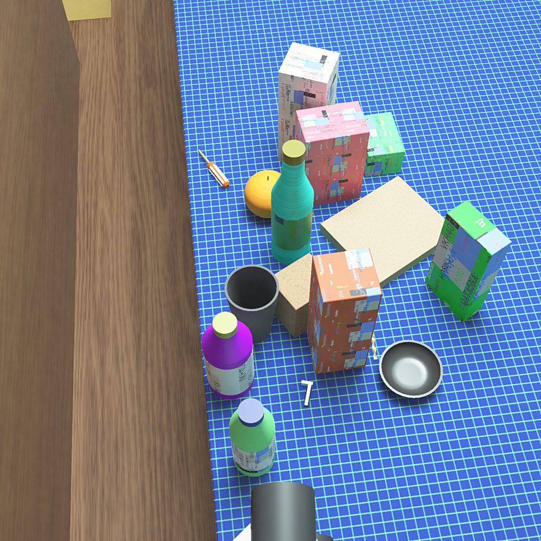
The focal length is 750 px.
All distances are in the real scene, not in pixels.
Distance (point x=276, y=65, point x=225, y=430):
708 mm.
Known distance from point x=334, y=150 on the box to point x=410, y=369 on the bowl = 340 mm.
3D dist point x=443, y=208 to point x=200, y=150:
419 mm.
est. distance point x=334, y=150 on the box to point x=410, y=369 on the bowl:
340 mm.
